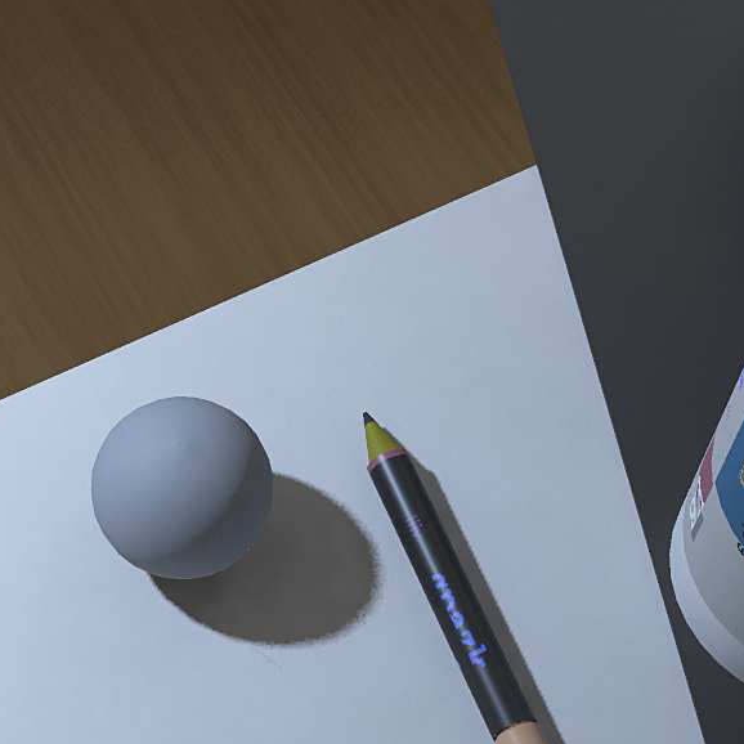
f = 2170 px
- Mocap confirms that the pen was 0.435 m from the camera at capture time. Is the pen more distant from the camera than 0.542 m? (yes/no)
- no
